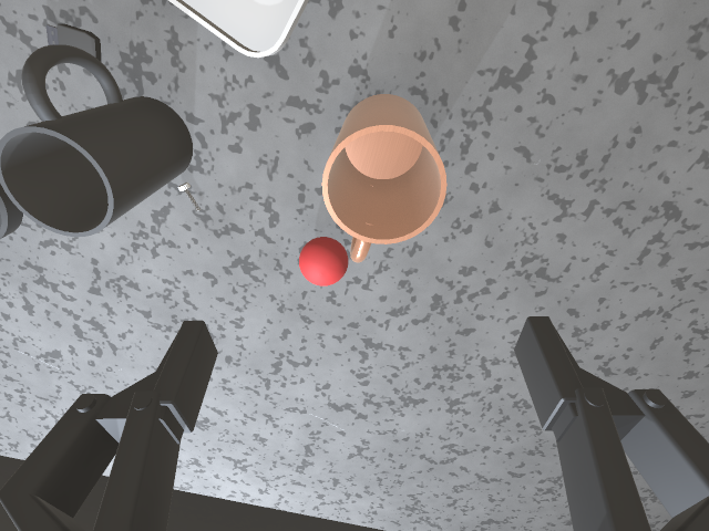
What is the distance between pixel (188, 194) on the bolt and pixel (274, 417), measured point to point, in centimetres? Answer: approx 29.7 cm
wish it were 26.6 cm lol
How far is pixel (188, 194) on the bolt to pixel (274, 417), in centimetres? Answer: Estimated: 29.7 cm.
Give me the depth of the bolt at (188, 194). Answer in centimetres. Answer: The bolt at (188, 194) sits about 33 cm away.
